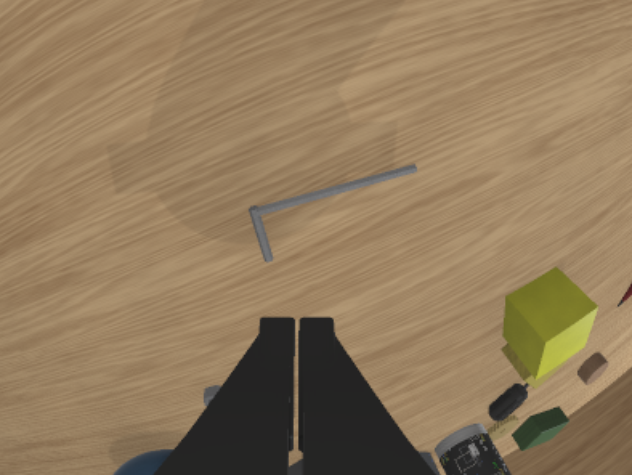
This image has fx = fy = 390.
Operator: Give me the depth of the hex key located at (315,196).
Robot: Approx. 17.7 cm.
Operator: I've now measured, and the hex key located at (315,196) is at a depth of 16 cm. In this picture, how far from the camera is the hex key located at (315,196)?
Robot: 16 cm.
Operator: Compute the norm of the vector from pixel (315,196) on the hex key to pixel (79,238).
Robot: Approx. 10.5 cm.
